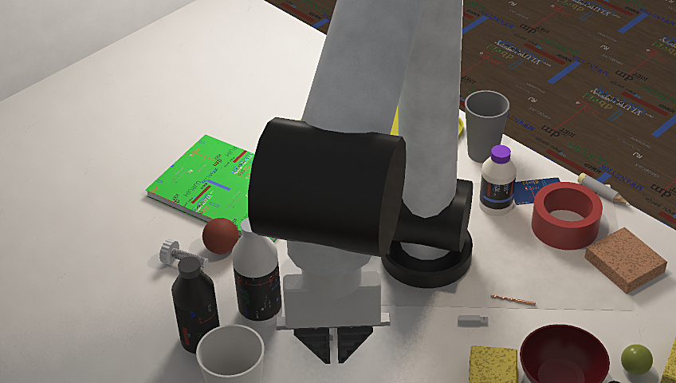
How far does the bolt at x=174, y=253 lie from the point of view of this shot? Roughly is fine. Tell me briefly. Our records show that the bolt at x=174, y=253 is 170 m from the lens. I think there's been a mix-up: it looks like 170 centimetres, not 170 m.
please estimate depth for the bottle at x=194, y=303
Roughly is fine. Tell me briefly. Depth: 151 centimetres.
